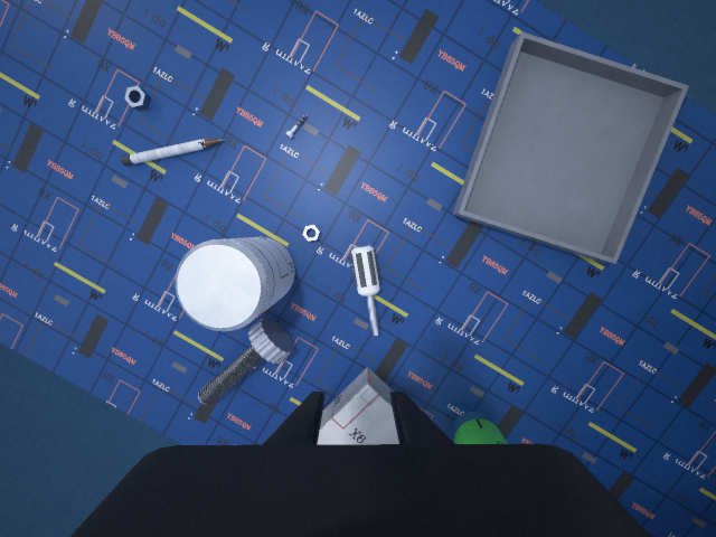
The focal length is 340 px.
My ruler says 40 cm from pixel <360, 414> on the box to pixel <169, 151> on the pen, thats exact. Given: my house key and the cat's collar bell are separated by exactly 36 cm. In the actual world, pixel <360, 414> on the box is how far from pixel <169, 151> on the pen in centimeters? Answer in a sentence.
The segment joining pixel <360, 414> on the box and pixel <169, 151> on the pen has a length of 40 cm.
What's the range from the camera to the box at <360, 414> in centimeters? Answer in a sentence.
The box at <360, 414> has a depth from the camera of 41 cm.
